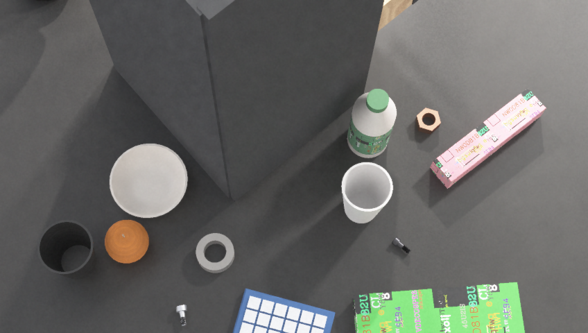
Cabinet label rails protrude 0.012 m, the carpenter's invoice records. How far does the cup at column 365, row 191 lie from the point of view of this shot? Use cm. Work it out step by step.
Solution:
Actual span ≈ 8.0 cm
Opposite edges: (345, 211), (383, 168)
Span in the image = √((383 - 345)² + (211 - 168)²) = 57 px
Focal length ≈ 990 px
Depth = focal length · actual span / span in the image = 990 · 8.0 / 57 = 138.9 cm
